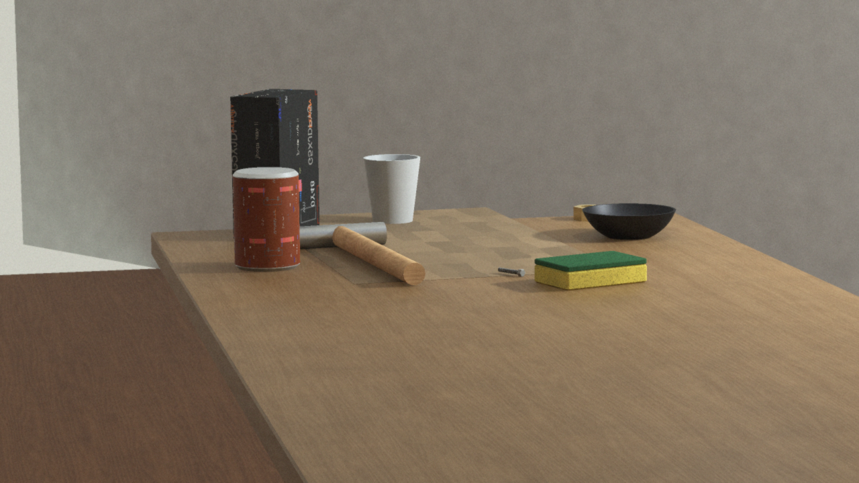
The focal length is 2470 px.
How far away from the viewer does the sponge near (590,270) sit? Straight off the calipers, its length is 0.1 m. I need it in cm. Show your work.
Real span = 10.0 cm, as given
Edges: (535, 276), (646, 265)
Span in pixels = sqrt((646 - 535)^2 + (276 - 265)^2) = 112 px
Depth = focal length * real span / span in pixels = 2470 * 10.0 / 112 = 220.5 cm
